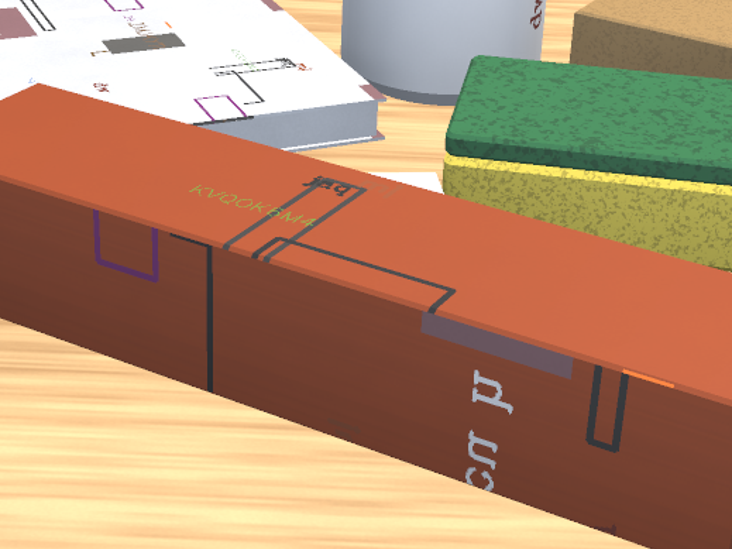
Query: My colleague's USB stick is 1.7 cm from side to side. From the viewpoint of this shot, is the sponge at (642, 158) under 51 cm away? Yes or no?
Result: Yes.
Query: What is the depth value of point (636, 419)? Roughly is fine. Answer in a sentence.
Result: It's 30 cm away.
